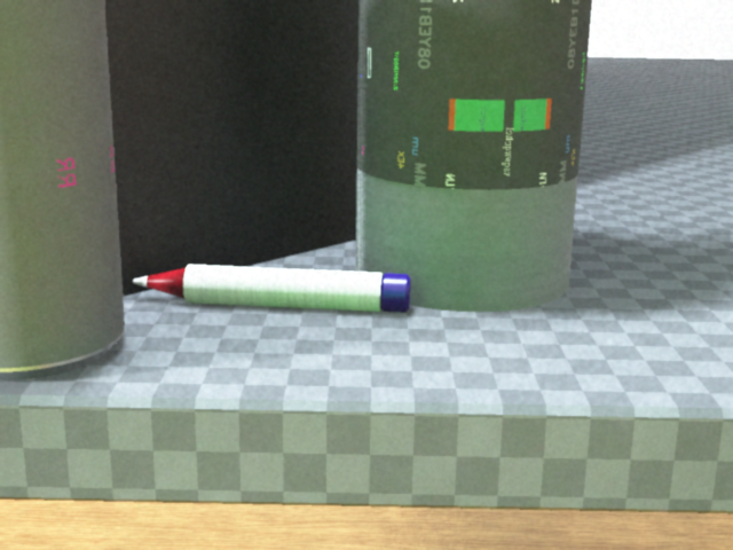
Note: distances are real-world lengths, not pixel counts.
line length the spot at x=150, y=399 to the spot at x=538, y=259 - 134 millimetres
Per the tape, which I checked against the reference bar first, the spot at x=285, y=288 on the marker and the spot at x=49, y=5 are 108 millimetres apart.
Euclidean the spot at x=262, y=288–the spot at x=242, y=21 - 90 millimetres
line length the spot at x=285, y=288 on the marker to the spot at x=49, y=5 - 108 millimetres
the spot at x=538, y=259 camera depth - 296 millimetres
